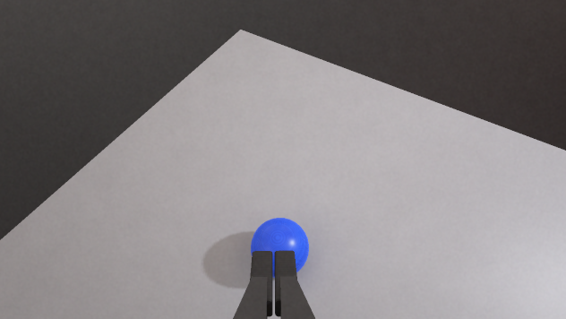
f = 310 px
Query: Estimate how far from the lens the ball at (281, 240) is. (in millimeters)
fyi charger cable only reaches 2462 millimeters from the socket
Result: Approximately 325 millimeters
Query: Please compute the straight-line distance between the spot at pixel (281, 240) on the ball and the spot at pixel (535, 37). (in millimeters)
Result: Approximately 1971 millimeters
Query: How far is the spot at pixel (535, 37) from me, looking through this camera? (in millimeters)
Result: Approximately 1606 millimeters
